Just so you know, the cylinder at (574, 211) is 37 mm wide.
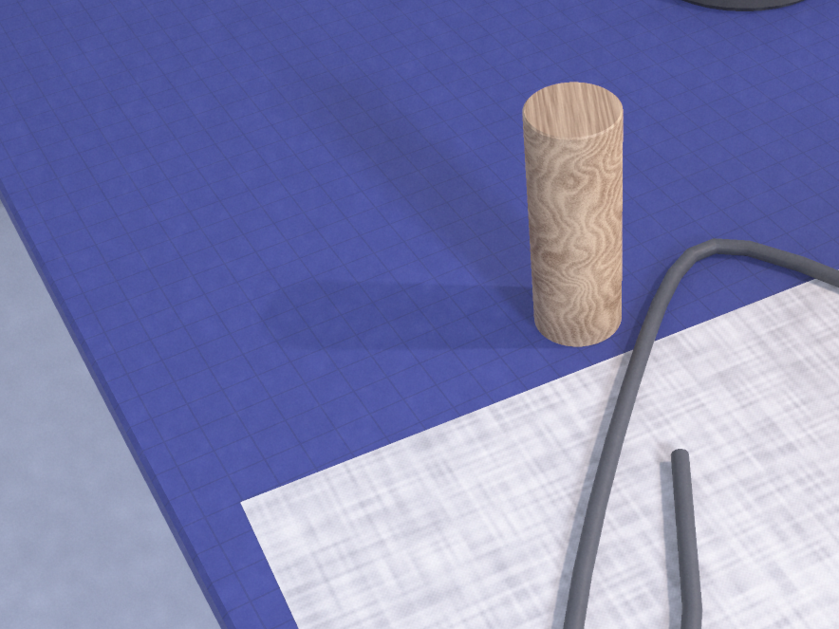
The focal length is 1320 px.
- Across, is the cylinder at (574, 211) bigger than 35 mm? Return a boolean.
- true
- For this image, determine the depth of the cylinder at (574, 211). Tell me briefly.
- 509 mm.
